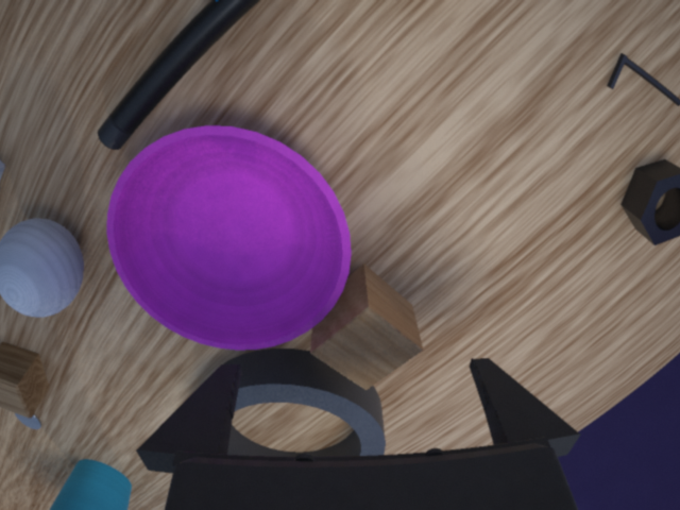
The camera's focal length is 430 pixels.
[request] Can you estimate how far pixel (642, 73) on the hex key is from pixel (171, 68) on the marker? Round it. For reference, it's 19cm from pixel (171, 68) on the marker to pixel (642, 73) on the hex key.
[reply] 19cm.
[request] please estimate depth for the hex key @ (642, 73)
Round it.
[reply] Roughly 14cm.
